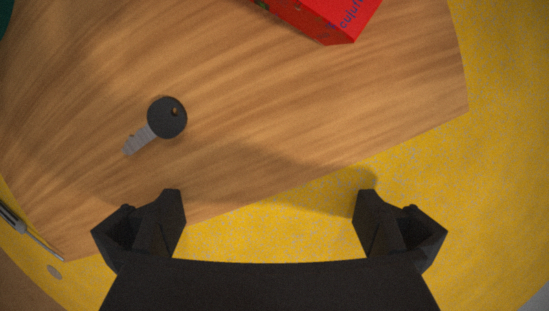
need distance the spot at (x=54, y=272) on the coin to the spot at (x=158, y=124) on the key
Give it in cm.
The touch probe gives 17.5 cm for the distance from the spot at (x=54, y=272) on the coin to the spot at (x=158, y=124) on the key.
17.5
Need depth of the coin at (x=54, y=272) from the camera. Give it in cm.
12.1
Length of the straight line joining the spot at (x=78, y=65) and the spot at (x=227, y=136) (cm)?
6.8
